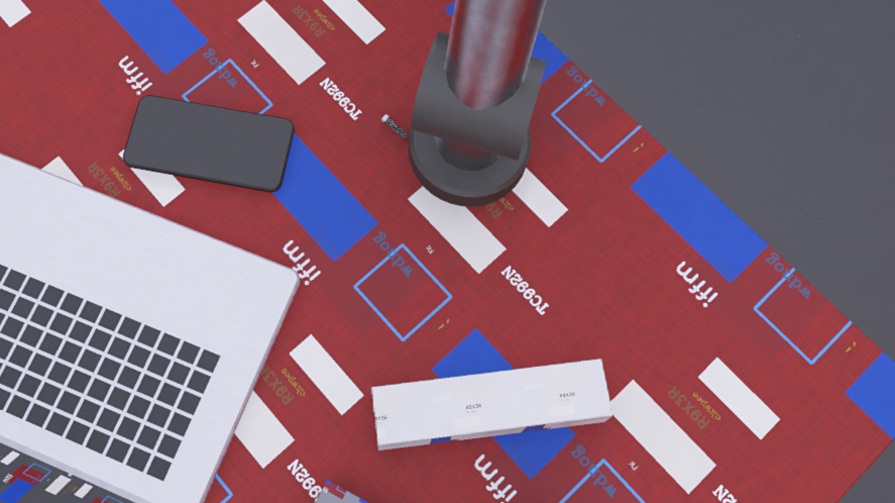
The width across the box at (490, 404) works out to 5 cm.
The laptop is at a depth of 95 cm.
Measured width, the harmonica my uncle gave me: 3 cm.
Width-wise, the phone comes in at 7 cm.
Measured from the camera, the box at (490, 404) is 91 cm away.
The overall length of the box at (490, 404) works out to 19 cm.
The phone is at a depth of 104 cm.
